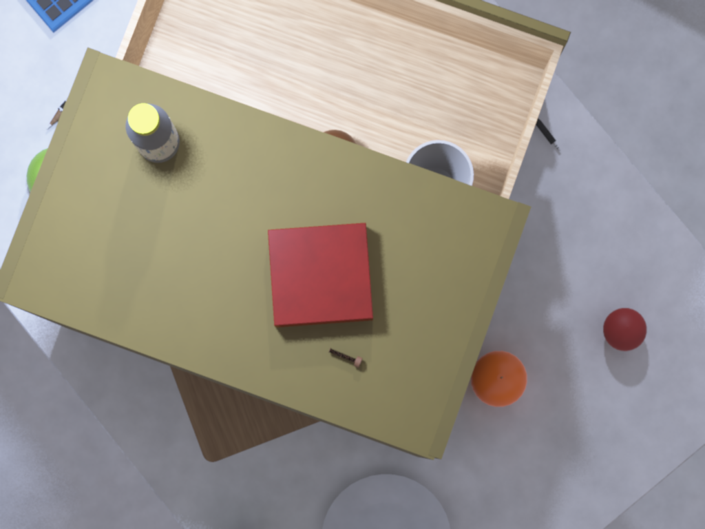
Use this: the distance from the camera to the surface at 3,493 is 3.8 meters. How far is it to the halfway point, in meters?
1.9 meters
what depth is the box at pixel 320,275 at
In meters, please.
2.29 meters
